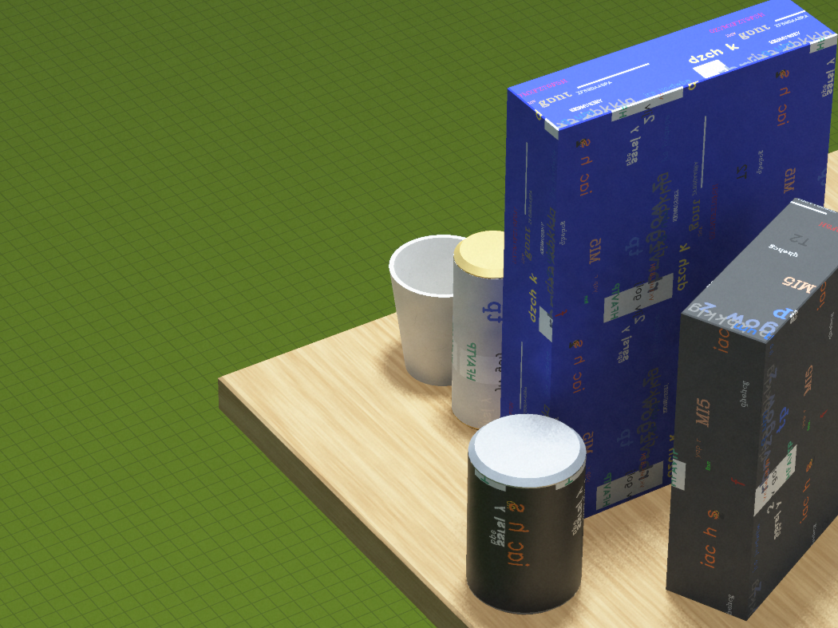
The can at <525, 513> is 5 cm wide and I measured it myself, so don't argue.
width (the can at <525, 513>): 5 cm
